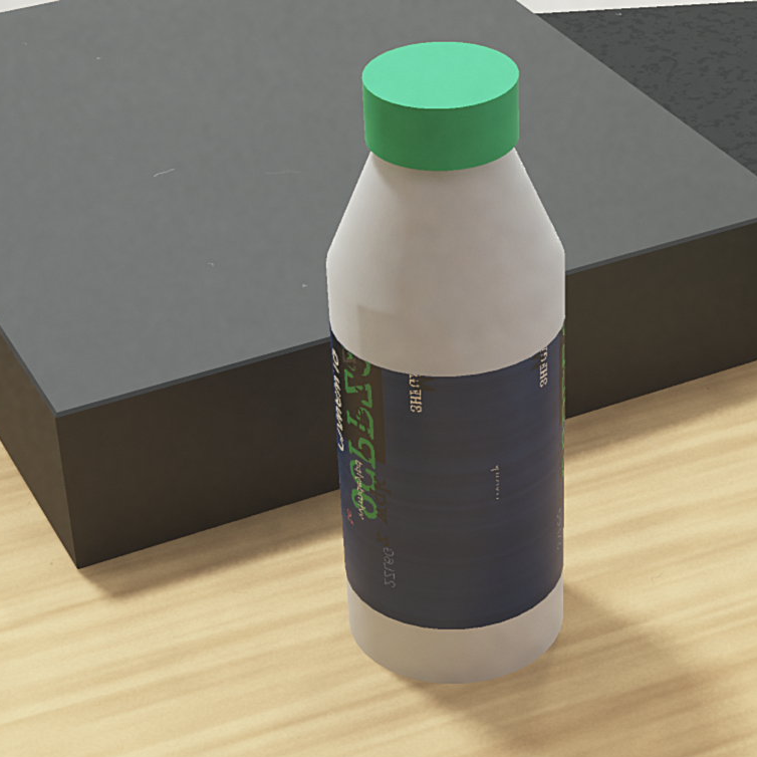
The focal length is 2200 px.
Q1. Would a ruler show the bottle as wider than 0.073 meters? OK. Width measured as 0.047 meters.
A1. nope

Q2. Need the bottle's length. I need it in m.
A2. 0.137 meters

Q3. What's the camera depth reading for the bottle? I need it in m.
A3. 0.43 meters

